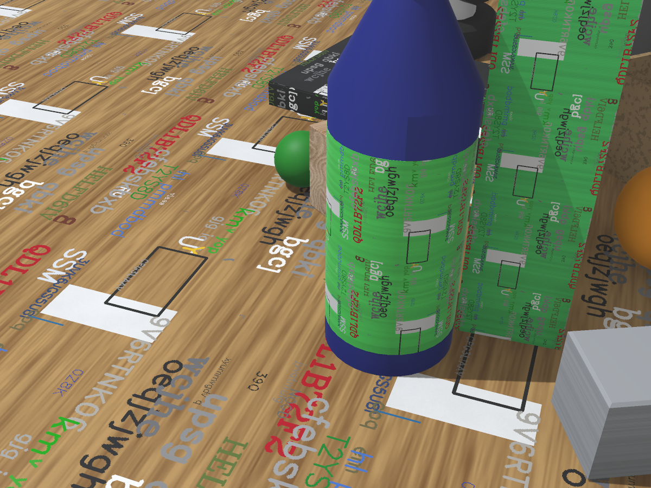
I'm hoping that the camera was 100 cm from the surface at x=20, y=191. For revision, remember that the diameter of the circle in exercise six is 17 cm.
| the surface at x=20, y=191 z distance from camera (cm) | 55.5 |
